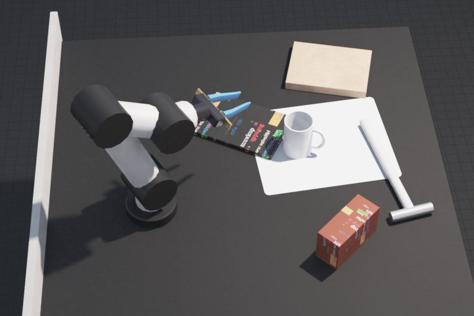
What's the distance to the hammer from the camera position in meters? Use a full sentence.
Seen from the camera, the hammer lies at a depth of 2.67 meters.

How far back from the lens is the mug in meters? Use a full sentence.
Relative to the camera, the mug sits at a depth of 2.68 meters.

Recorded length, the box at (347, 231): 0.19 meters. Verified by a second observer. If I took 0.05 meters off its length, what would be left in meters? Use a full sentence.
That comes to 0.14 meters.

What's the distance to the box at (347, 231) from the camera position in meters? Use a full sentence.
The range from the camera to the box at (347, 231) is 2.53 meters.

